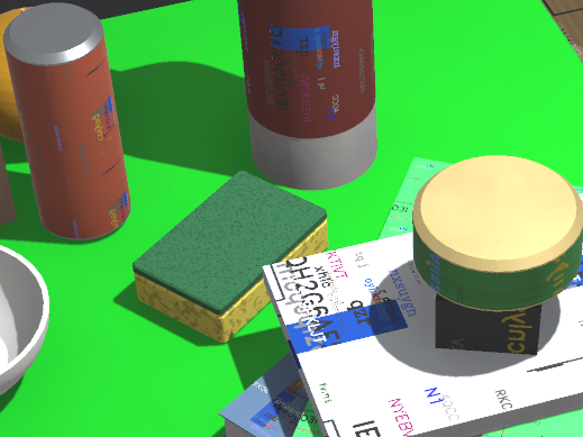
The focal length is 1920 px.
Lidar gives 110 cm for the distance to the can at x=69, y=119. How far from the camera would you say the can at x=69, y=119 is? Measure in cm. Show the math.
Distance from the camera = 110.0 cm (as stated)
So the depth is 110.0 cm.
